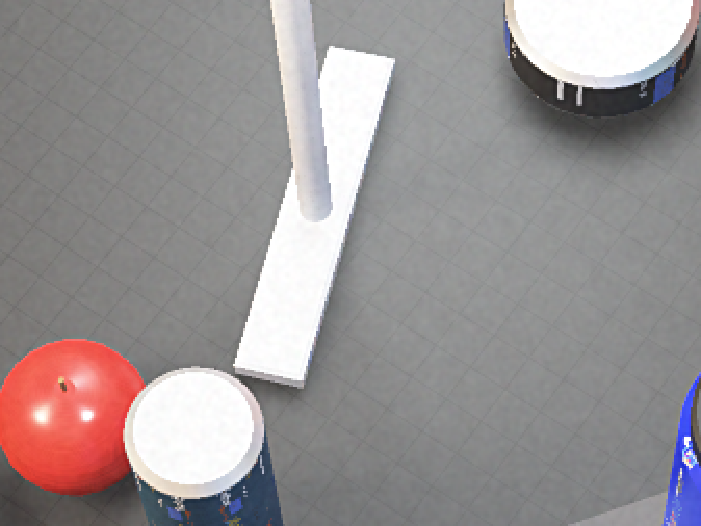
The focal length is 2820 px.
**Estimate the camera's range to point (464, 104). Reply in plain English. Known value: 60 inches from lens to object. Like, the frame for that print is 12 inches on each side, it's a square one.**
The stated value is 60 inches.

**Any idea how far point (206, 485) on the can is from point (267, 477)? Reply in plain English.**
Straight line: 2 inches.

